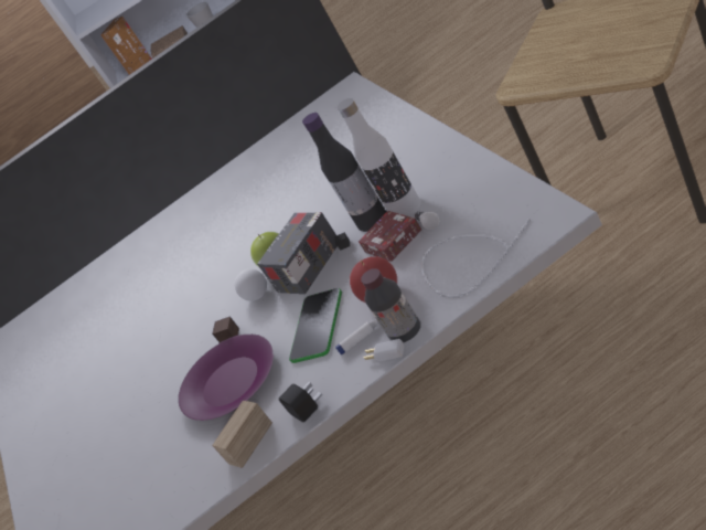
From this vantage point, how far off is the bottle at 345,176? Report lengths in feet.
5.3 feet
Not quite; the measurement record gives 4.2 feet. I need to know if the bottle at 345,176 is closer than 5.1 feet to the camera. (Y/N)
Y
